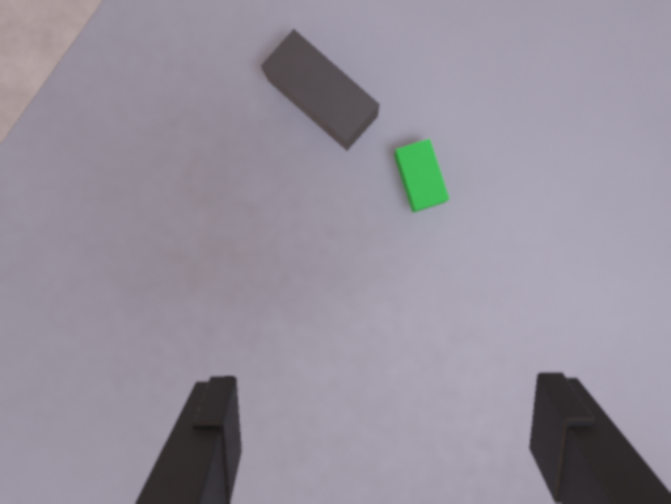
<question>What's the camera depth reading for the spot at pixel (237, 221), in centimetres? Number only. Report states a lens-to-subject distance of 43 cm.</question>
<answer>43</answer>
